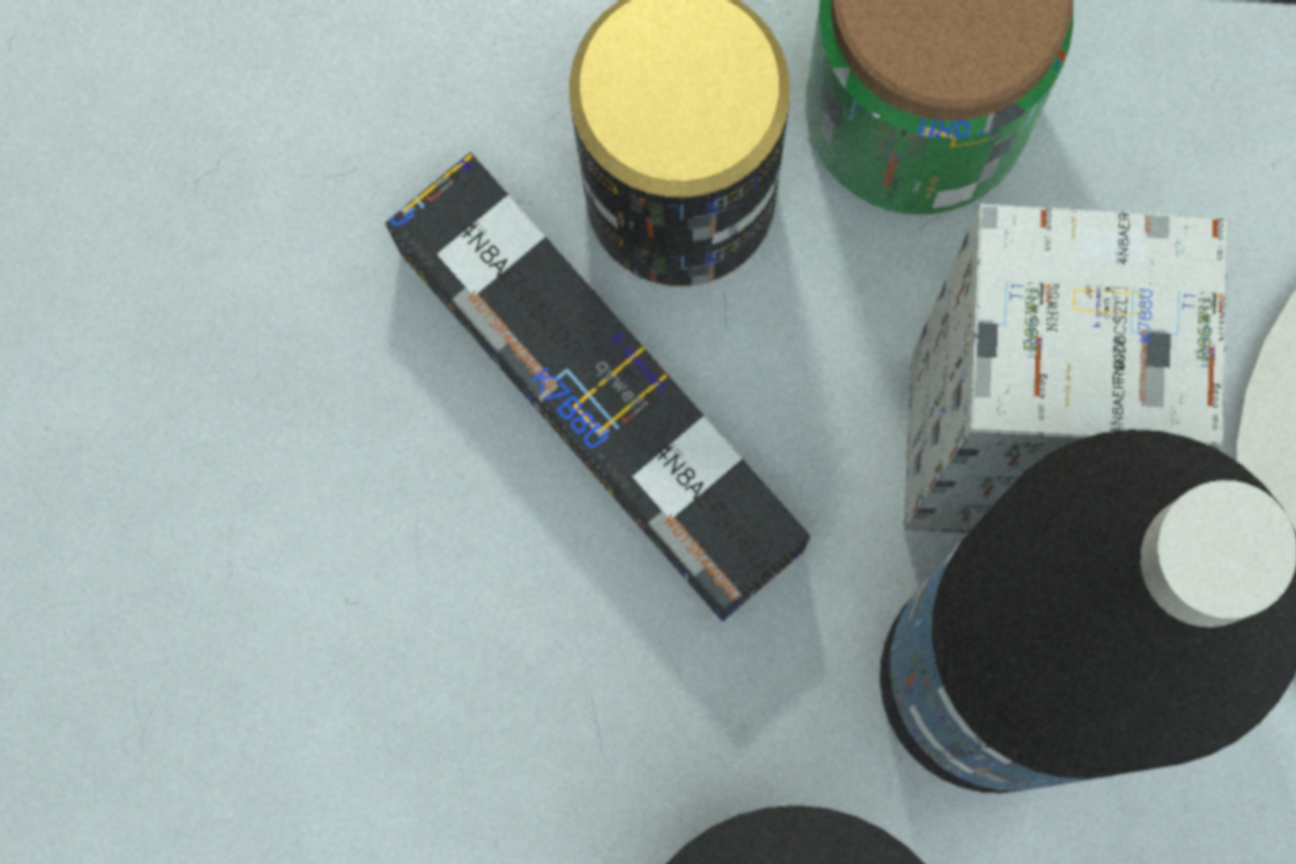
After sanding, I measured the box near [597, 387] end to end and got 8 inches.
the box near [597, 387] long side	8 inches
